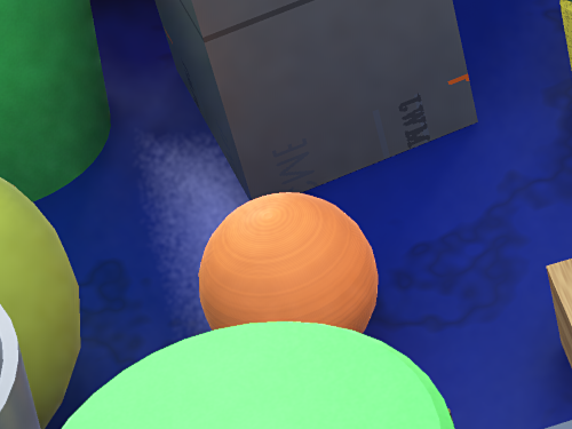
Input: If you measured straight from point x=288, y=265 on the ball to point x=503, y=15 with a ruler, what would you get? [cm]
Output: roughly 15 cm
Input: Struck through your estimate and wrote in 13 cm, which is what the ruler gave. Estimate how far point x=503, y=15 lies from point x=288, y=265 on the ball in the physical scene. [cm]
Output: 13 cm
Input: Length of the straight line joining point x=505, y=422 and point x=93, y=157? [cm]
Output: roughly 14 cm
